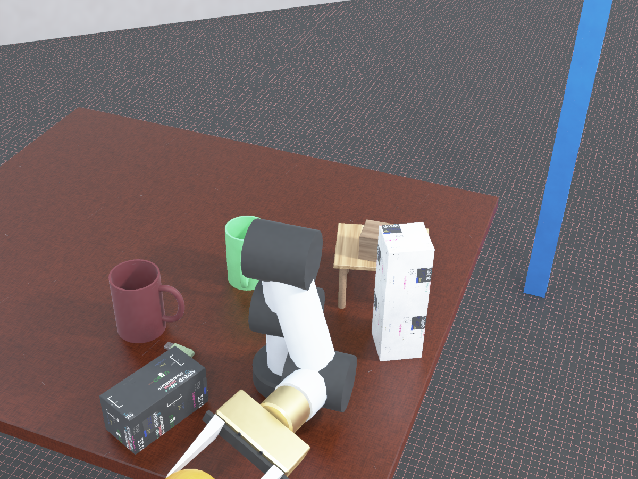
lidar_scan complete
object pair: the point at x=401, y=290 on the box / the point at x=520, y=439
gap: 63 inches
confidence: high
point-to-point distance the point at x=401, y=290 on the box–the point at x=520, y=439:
63 inches.
